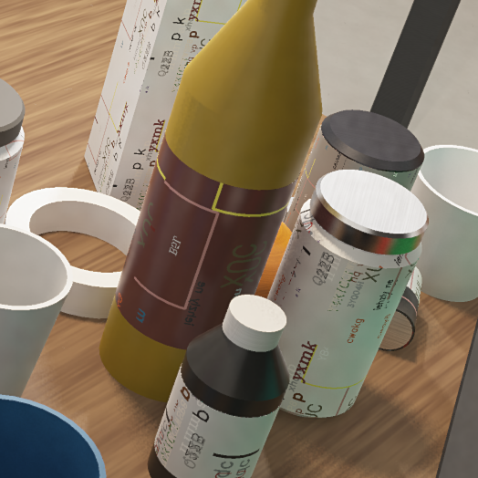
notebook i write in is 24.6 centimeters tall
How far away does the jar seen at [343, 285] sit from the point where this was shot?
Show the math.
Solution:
Actual size ≈ 6.9 cm
Opposite edges: (278, 269), (391, 319)
Size in pixels = √((391 − 278)² + (319 − 269)²) = 124 px
Focal length ≈ 1560 px
Depth = focal length × actual size ÷ size in pixels = 1560 × 6.9 ÷ 124 = 86.8 cm
